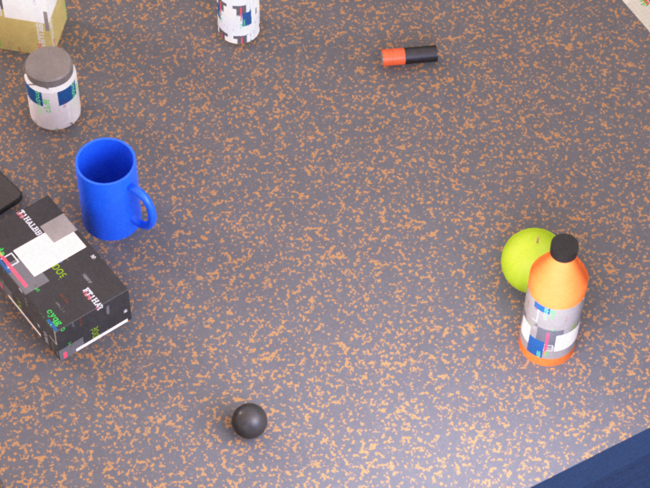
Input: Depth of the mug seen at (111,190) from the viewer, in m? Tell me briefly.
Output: 2.31 meters from the camera.
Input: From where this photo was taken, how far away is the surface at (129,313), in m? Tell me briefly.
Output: The camera is 2.31 meters from the surface at (129,313).
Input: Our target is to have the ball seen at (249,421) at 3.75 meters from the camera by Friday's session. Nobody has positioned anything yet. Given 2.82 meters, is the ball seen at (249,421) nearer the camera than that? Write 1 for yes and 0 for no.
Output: 1
